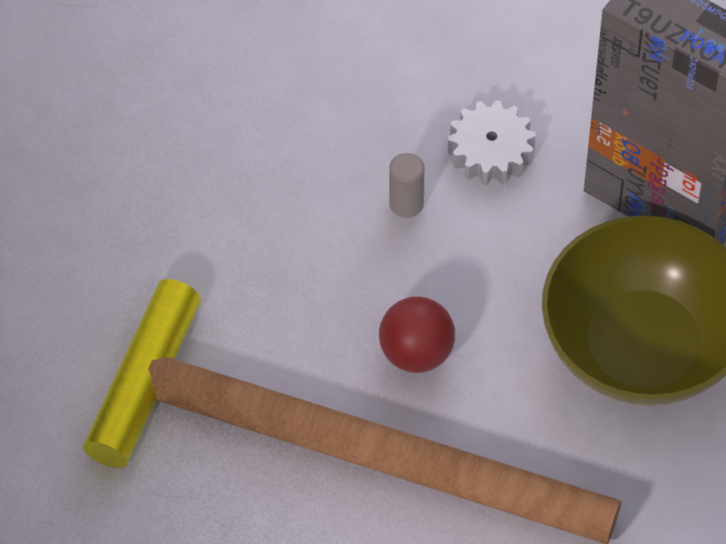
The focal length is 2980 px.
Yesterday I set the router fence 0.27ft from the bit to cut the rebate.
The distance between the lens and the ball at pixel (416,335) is 5ft.
